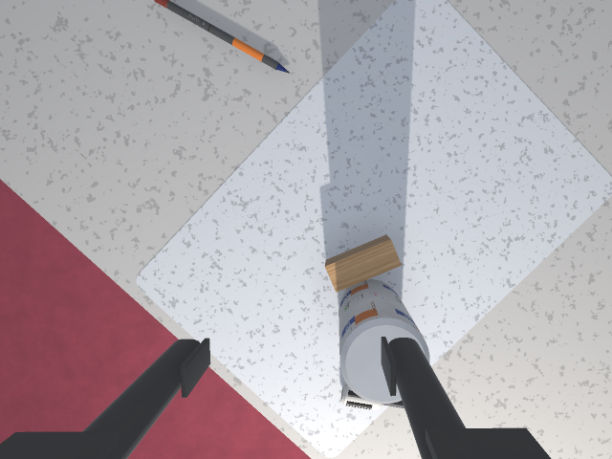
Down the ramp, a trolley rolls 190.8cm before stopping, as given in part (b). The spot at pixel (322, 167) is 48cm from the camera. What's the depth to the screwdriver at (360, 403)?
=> 48.2cm.
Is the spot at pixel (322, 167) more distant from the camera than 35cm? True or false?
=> True.
